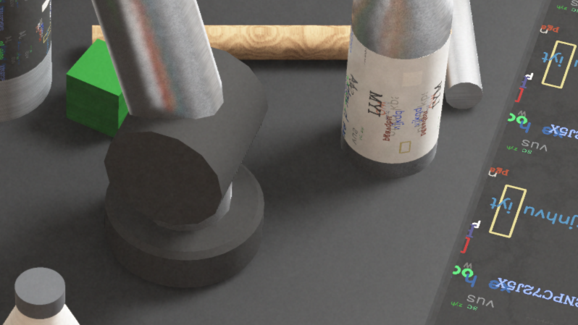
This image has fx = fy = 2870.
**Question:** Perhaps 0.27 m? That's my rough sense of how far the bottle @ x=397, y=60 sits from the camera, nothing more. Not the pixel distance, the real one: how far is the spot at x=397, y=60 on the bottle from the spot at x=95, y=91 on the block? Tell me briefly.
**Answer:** About 0.22 m apart.

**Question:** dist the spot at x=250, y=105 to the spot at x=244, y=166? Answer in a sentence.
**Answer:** I'd say 0.08 m.

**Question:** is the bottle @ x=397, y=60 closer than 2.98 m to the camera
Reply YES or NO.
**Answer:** YES

